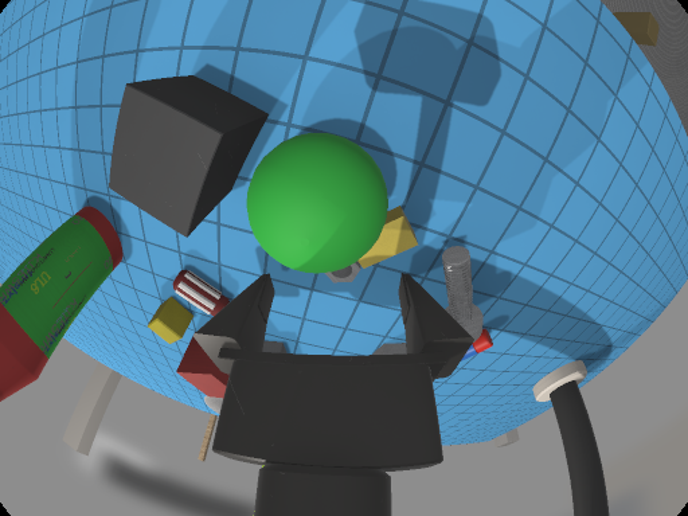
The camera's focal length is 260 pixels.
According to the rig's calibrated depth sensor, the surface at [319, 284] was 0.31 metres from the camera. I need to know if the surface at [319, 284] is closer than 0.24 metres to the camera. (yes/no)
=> No
